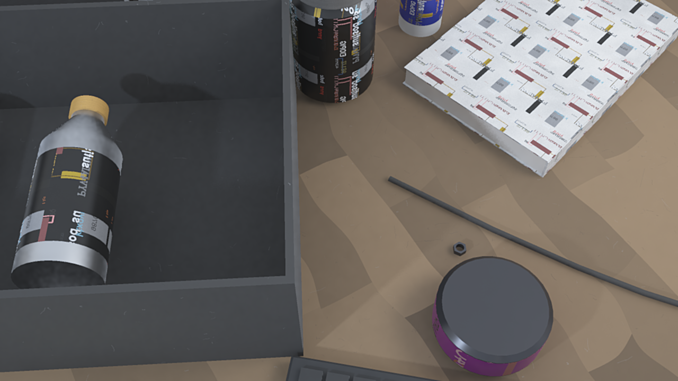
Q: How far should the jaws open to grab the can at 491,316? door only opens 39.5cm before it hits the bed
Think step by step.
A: Depth ≈ 51.5 cm
Edge pixels: (438, 289), (544, 342)
Size in pixels = √((544 - 438)² + (342 - 289)²) = 119 px
Focal length ≈ 720 px
True size = depth × size in pixels / focal length = 51.5 × 119 / 720 = 8.5 cm
